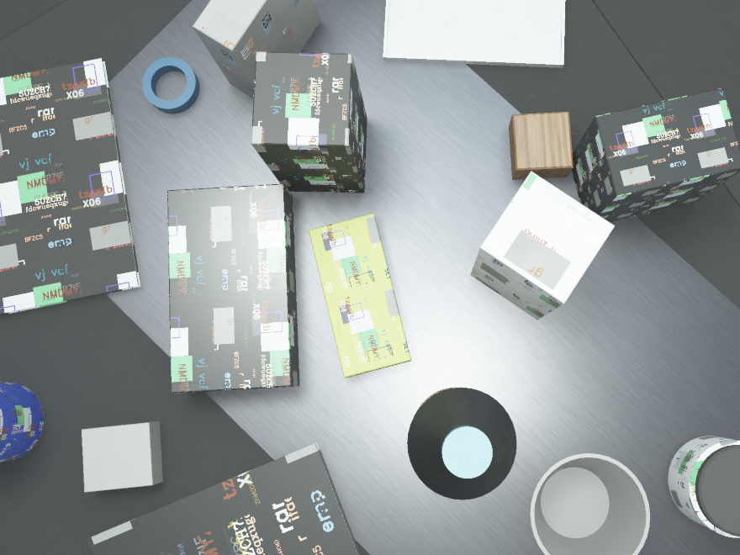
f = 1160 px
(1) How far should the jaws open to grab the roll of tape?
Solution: 4.6 cm, roughly.
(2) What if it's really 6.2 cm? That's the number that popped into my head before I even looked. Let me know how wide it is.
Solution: Probably around 4.6 cm.
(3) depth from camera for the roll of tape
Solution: Roughly 103.1 cm.
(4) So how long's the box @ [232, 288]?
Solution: It's about 16.5 cm long.
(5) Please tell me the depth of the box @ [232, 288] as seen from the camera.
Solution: Looks like 94.4 cm.
